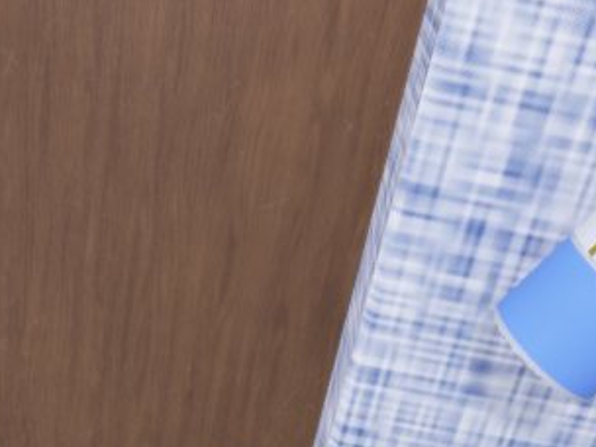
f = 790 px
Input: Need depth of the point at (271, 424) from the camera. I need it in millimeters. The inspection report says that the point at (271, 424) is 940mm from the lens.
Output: 940mm
